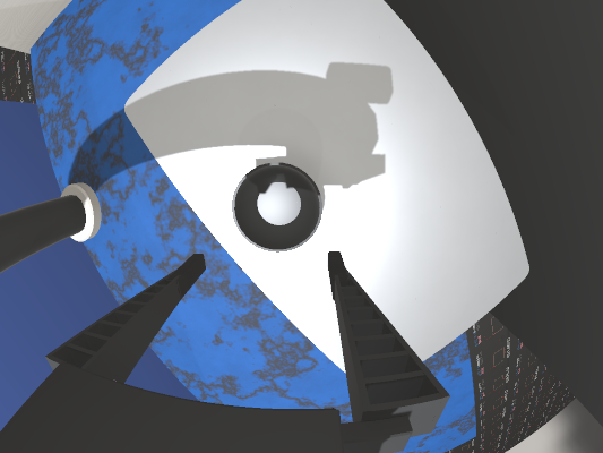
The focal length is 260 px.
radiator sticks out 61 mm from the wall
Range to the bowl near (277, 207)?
312 mm
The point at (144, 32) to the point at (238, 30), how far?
146 mm
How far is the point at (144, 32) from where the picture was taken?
254 mm
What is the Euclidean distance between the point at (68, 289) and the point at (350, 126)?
627 mm
